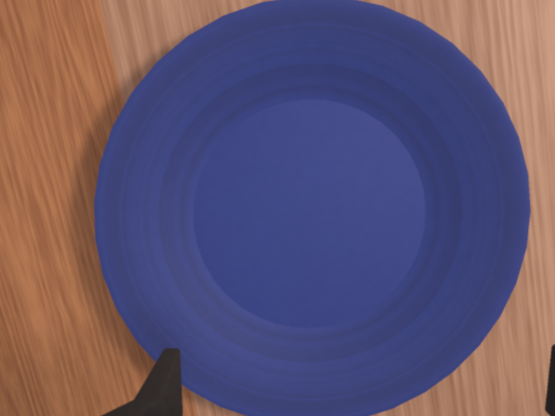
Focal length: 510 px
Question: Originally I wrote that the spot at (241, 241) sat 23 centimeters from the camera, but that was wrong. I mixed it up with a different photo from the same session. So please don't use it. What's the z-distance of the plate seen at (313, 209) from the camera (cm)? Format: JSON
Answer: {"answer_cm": 28.7}

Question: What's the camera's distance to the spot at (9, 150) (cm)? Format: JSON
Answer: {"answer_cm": 28}

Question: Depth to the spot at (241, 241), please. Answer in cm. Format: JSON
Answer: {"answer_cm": 28.9}

